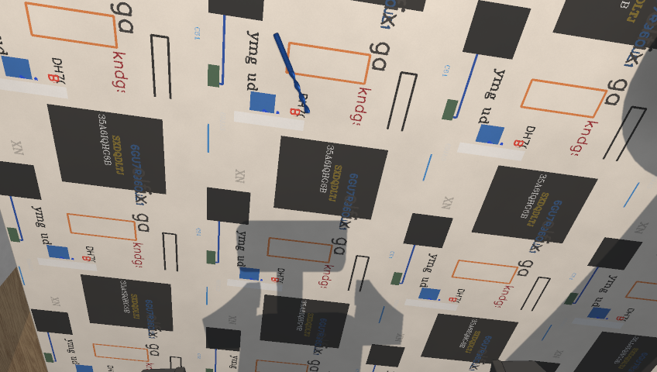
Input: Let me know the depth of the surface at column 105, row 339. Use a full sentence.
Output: The depth of the surface at column 105, row 339 is 17.3 inches.
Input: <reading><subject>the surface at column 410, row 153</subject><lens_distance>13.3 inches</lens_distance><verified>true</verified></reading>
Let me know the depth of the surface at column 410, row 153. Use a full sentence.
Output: The scene depth at the surface at column 410, row 153 is 13.3 inches.
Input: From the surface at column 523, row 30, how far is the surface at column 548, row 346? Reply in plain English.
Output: Straight-line distance, the surface at column 523, row 30 to the surface at column 548, row 346: 12.6 inches.
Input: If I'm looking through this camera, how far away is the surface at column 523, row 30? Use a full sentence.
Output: The surface at column 523, row 30 has a depth from the camera of 11.4 inches.
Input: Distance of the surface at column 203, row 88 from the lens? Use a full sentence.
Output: The distance from the camera to the surface at column 203, row 88 is 12.3 inches.
